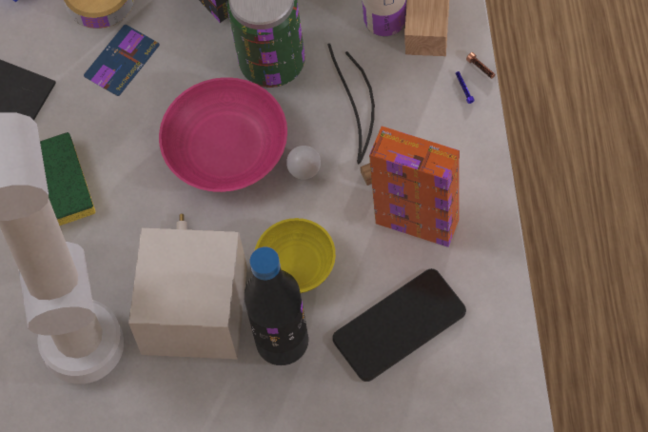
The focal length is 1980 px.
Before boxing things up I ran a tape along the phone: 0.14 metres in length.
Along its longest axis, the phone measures 0.14 metres.
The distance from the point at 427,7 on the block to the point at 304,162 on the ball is 0.24 metres.
